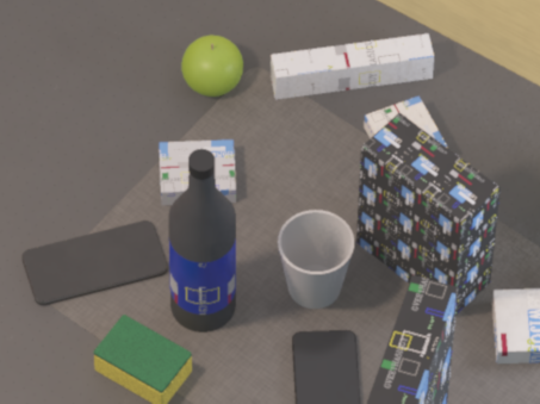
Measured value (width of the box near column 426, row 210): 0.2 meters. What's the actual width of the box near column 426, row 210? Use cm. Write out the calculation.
Actual size = 20.0 cm (as stated)
No estimate is needed, so the answer is 20.0 cm.
